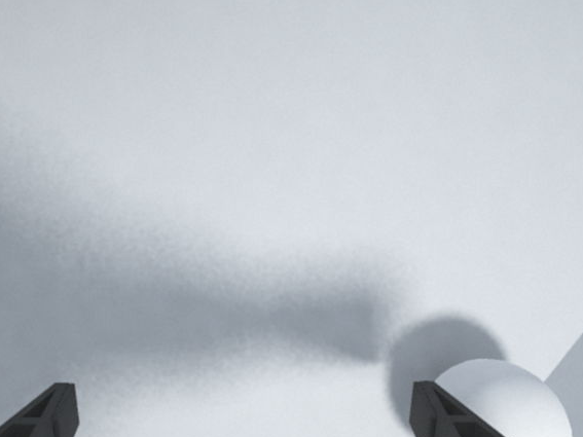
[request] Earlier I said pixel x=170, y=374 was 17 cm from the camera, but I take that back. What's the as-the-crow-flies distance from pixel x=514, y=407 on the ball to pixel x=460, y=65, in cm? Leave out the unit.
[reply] 11
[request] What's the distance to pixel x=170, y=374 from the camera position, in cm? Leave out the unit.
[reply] 17.8
